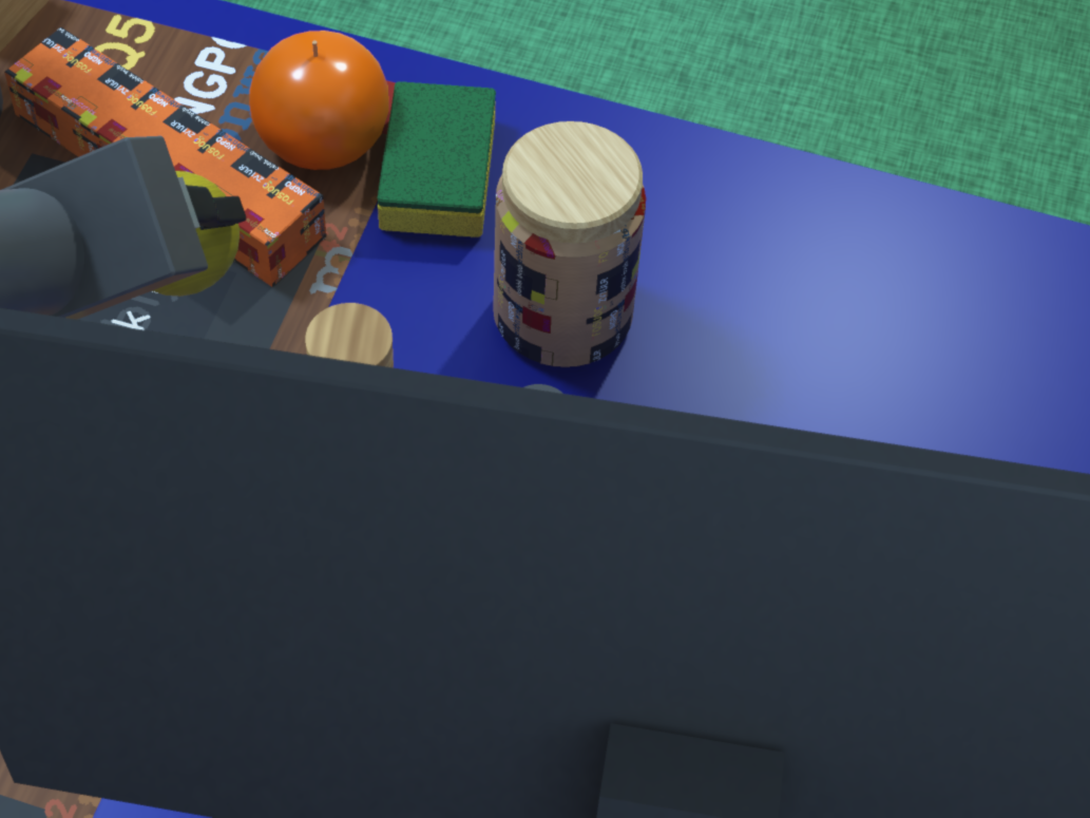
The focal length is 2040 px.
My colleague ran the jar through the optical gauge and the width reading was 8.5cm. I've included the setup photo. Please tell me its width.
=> Edge to edge, the jar spans 8.5cm.
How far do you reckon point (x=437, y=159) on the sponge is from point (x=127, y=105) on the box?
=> Straight-line distance, point (x=437, y=159) on the sponge to point (x=127, y=105) on the box: 20.6cm.
